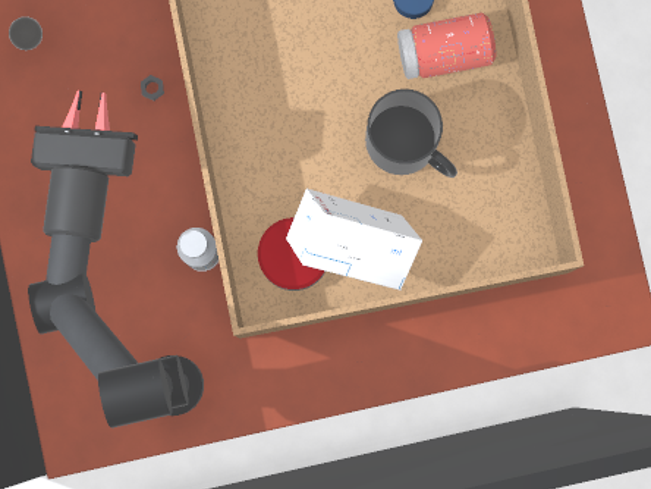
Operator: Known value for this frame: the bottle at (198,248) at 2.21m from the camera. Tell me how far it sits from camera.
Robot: 2.21m
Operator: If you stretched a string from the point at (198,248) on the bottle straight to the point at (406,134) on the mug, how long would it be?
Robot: 0.39m
